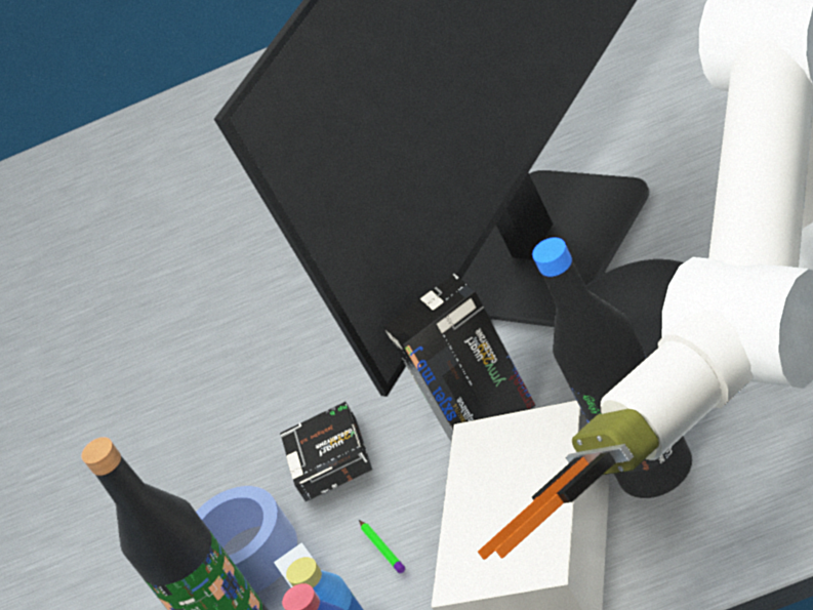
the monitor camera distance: 2.09 m
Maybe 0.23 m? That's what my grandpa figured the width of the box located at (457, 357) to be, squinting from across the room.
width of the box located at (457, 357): 0.1 m
